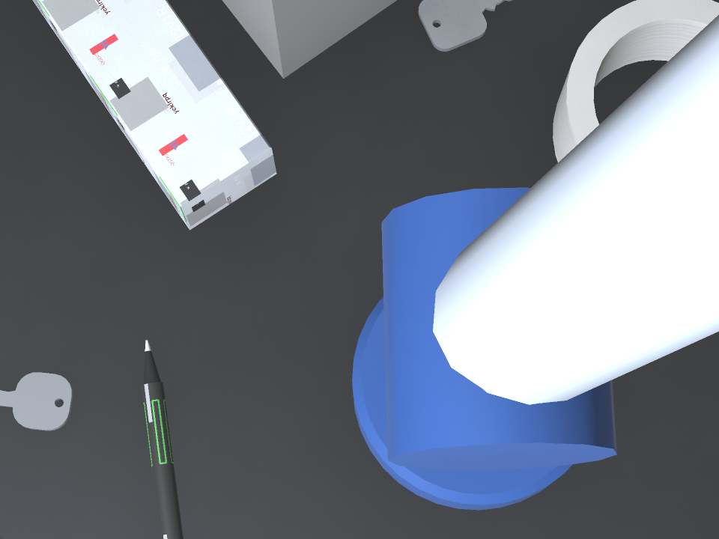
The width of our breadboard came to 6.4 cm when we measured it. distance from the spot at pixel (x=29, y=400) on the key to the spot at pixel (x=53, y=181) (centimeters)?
10.3
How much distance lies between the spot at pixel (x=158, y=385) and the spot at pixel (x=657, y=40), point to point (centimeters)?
27.7
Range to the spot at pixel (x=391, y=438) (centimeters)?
51.9
